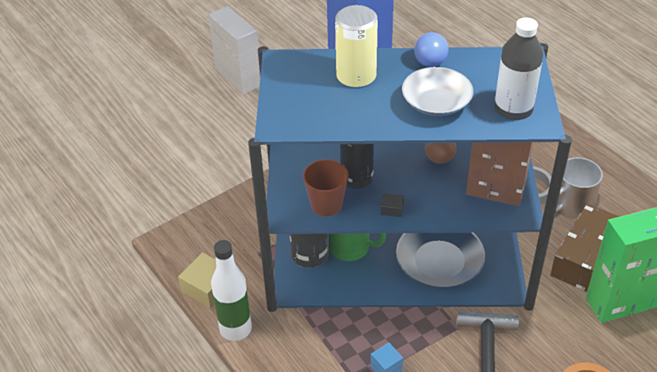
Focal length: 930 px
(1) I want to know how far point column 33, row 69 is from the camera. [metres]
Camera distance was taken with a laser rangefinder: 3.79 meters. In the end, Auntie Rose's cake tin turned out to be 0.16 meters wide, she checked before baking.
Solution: 3.79 m
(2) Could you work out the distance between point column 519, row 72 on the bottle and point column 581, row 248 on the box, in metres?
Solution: about 0.49 m
